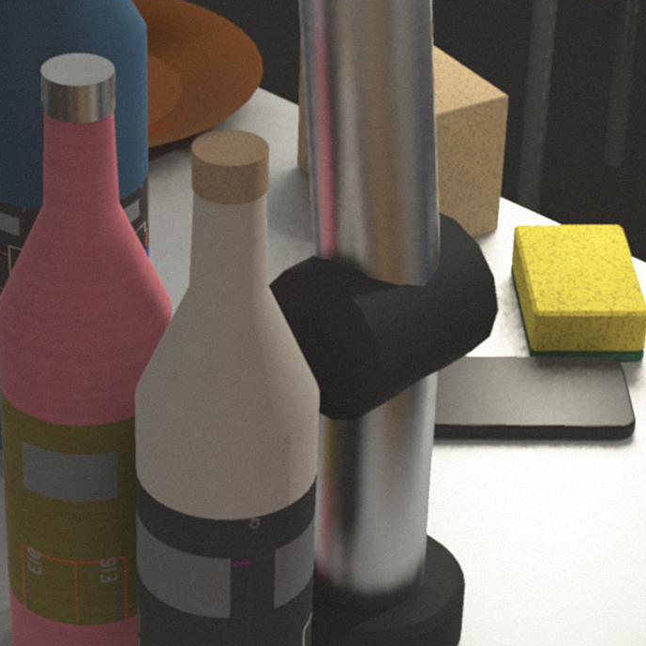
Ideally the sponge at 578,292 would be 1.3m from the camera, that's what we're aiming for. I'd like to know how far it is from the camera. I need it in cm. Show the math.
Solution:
Real size ~ 7.4 cm
Edge pixels: (516, 292), (642, 292)
Apparent size = 642 - 516 = 126 px
Focal length ~ 2360 px
Distance from the camera = focal length * real size / apparent size = 2360 * 7.4 / 126 = 138.6 cm
